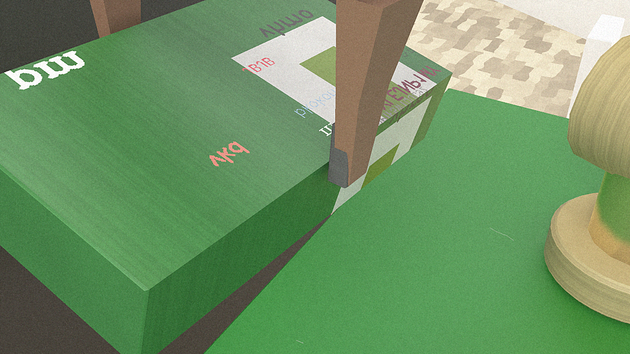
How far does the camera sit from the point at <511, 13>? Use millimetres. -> 3724
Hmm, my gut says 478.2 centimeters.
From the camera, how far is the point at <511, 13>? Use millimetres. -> 3724
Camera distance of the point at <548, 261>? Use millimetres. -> 577
